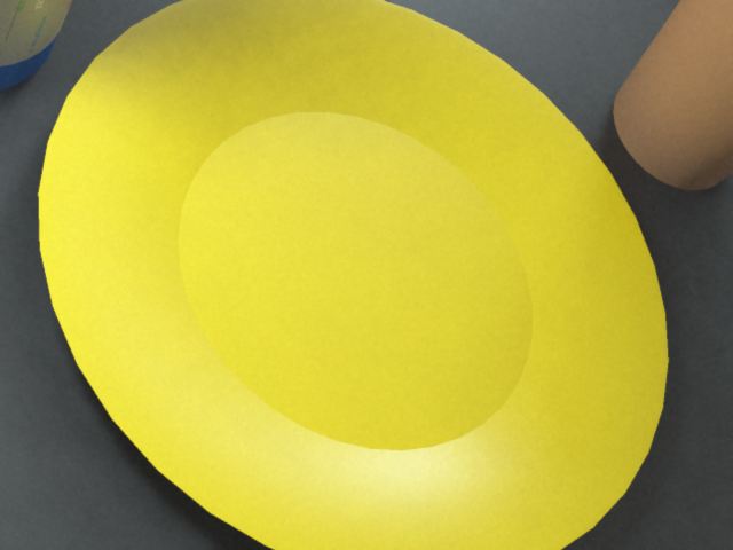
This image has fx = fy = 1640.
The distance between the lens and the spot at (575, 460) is 22.1 in.
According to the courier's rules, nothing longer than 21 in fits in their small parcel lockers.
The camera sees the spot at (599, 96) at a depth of 26.5 in.
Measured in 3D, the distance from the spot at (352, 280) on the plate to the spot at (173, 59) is 3.9 in.
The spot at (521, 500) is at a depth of 21.5 in.
